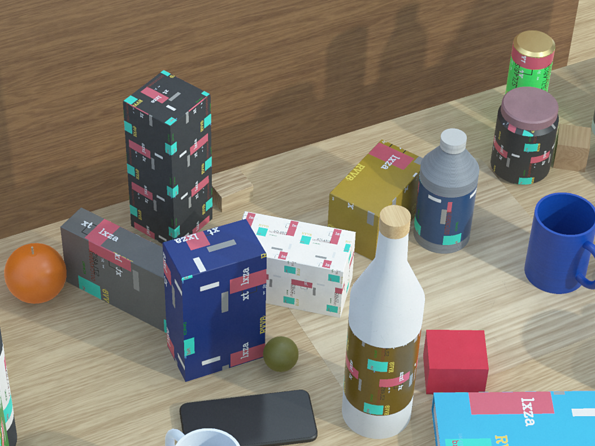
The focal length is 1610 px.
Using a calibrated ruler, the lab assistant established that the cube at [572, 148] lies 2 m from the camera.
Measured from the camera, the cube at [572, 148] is 2 m away.
